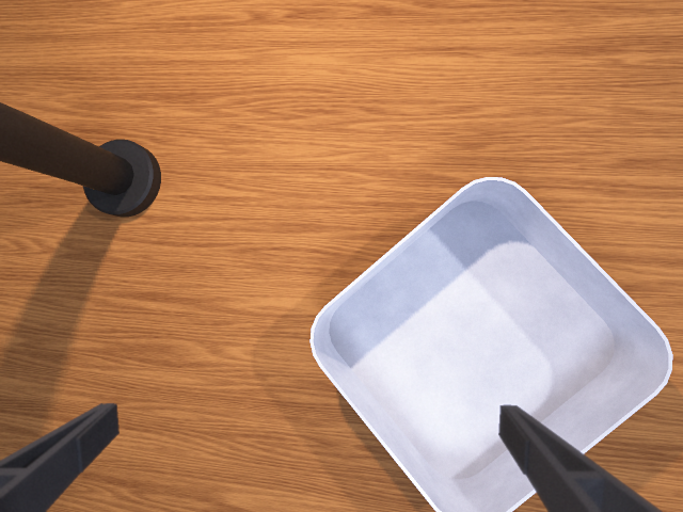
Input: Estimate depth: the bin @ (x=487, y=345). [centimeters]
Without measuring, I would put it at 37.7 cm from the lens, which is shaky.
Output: Roughly 43.8 cm.
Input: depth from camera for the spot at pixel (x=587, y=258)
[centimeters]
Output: Roughly 35.1 cm.
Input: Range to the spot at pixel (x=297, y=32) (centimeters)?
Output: Roughly 49.8 cm.
